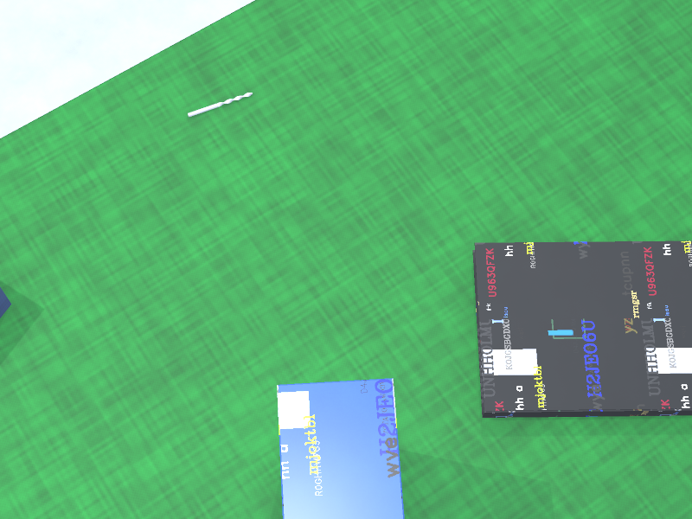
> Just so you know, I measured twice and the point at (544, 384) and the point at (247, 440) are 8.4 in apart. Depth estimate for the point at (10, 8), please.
82.7 in.
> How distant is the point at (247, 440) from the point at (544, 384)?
8.4 in.
